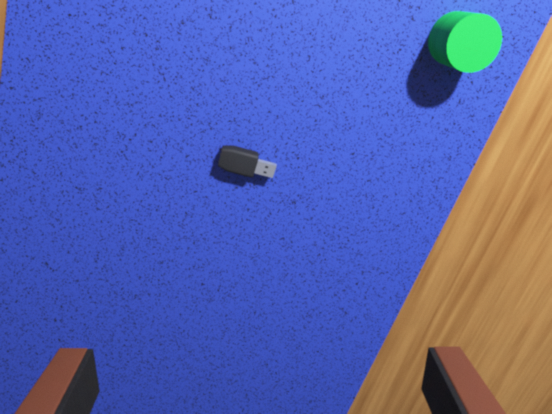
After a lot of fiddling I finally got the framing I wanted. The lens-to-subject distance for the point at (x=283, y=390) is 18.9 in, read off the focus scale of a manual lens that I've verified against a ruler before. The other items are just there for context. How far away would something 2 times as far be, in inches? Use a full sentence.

It works out to 37.8 in.

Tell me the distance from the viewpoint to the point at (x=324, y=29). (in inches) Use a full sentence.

The scene depth at the point at (x=324, y=29) is 13.2 in.

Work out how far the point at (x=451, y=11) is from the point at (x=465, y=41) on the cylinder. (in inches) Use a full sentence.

The distance from the point at (x=465, y=41) on the cylinder to the point at (x=451, y=11) is 1.5 in.

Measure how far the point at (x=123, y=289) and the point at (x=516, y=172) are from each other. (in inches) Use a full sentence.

The vector from the point at (x=123, y=289) to the point at (x=516, y=172) has a length of 13.8 in.

